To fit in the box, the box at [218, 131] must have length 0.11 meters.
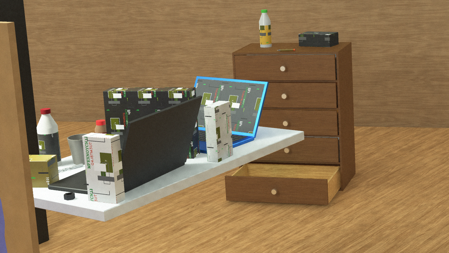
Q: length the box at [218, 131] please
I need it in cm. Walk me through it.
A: Distance from the camera ≈ 282.8 cm
Endpoints: (216, 102), (220, 161)
Apparent span = √((220 - 216)² + (161 - 102)²) = 59 px
Focal length ≈ 960 px
True span = distance from the camera × apparent span / focal length = 282.8 × 59 / 960 = 17.4 cm
